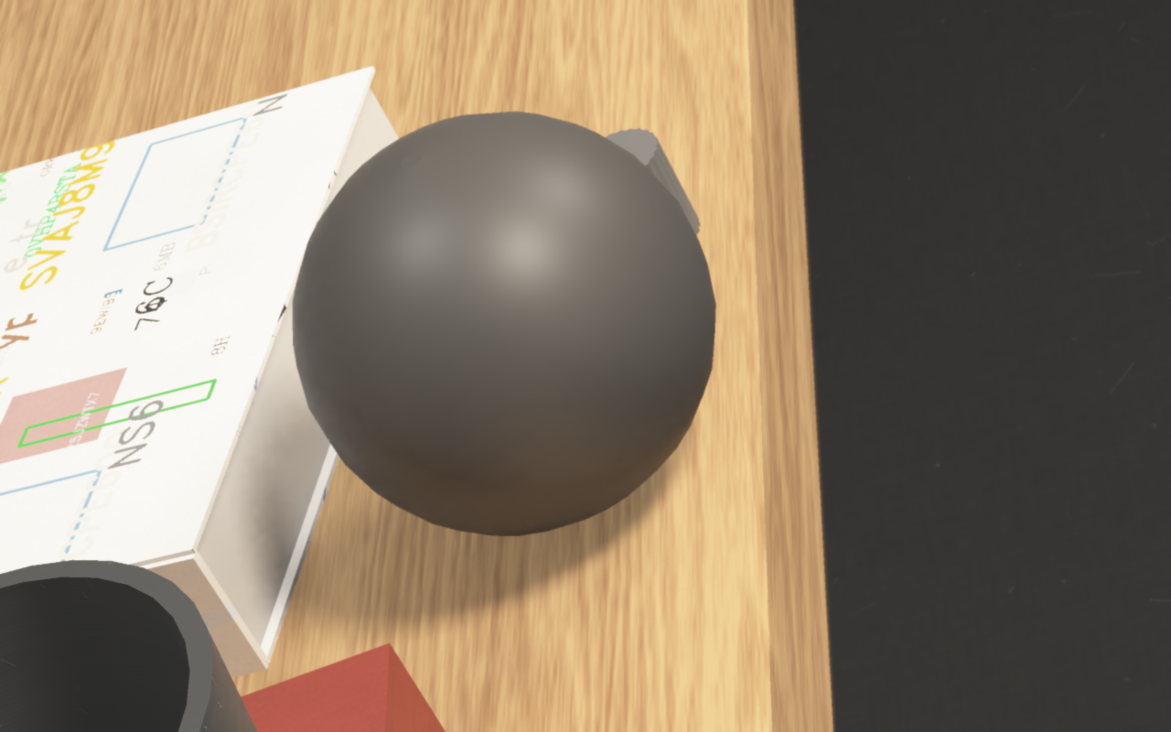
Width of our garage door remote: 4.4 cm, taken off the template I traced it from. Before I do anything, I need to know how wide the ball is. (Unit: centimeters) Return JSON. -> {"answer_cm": 6.6}
